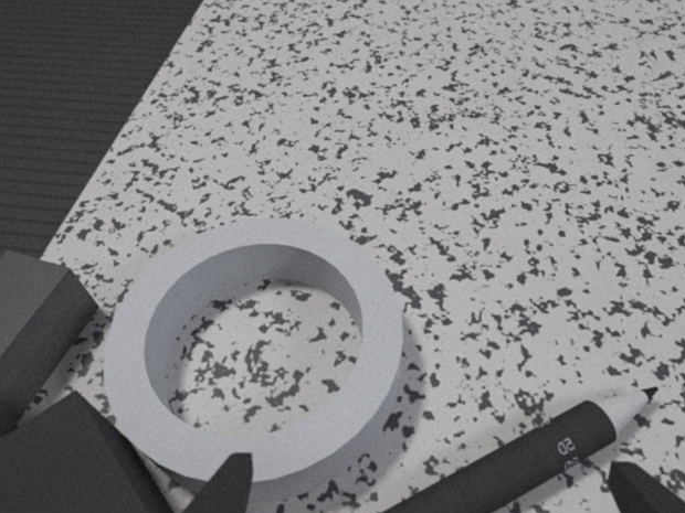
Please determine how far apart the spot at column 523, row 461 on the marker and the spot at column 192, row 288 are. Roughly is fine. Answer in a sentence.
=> The spot at column 523, row 461 on the marker and the spot at column 192, row 288 are 13 cm apart.
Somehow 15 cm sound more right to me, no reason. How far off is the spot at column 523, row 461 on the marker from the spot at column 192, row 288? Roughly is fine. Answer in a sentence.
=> The straight-line distance between the spot at column 523, row 461 on the marker and the spot at column 192, row 288 is 13 cm.
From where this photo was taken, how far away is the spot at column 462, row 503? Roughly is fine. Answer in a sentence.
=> The depth of the spot at column 462, row 503 is 16 cm.
